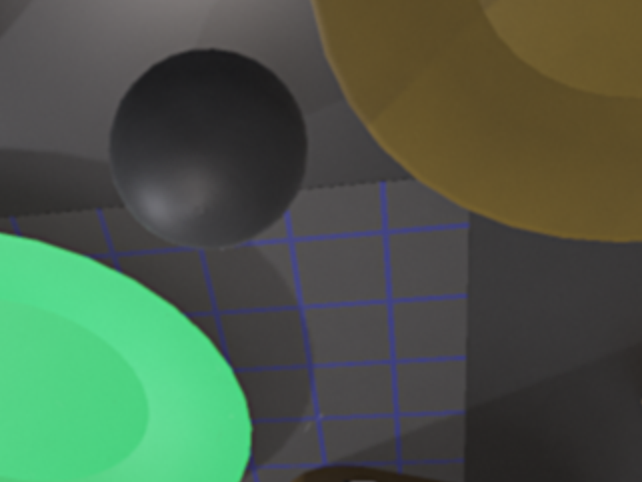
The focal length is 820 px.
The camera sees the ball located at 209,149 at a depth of 24 centimetres.
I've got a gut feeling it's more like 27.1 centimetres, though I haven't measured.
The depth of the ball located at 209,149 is 24 centimetres.
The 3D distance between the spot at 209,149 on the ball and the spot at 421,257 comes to 13.4 centimetres.
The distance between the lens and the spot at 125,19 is 27.7 centimetres.
